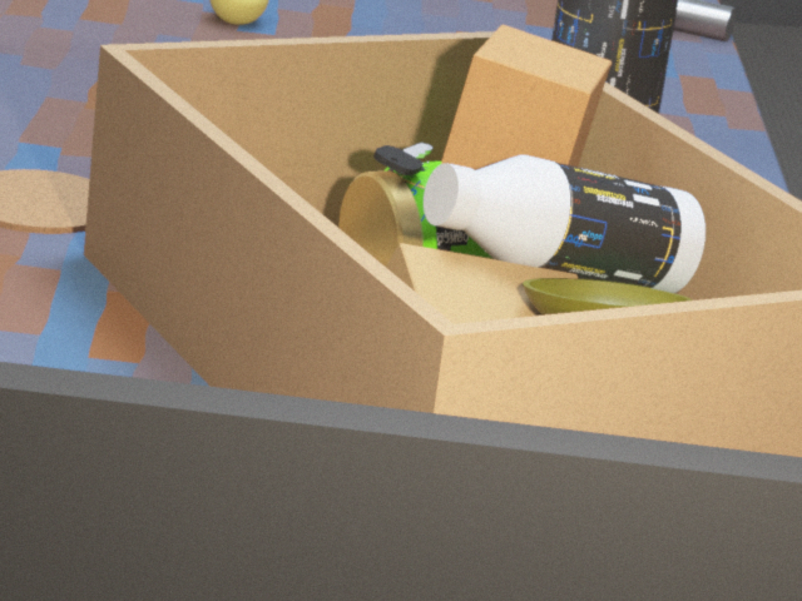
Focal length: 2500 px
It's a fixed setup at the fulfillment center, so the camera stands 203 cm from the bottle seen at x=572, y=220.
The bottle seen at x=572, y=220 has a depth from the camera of 203 cm.
